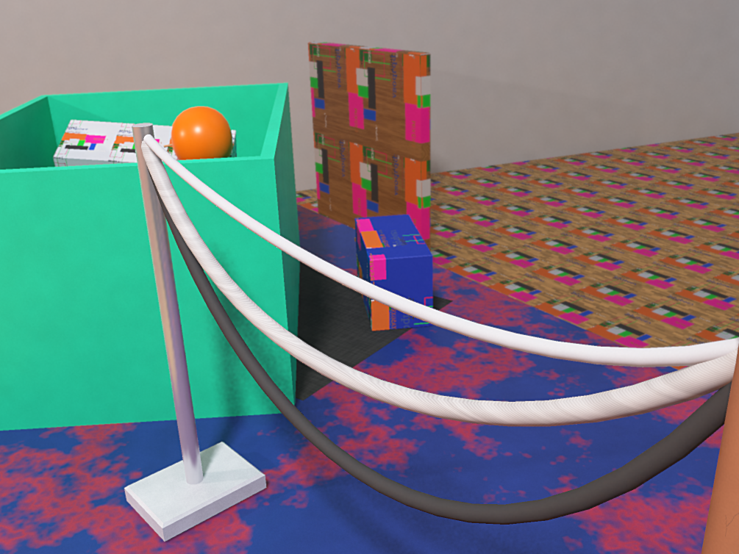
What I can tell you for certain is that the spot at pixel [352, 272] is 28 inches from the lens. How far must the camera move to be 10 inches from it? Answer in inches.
18
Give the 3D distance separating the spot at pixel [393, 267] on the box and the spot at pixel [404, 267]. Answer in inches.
0.3
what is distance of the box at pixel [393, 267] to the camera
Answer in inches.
22.7
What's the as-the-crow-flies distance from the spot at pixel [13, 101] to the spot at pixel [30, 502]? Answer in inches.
100.7
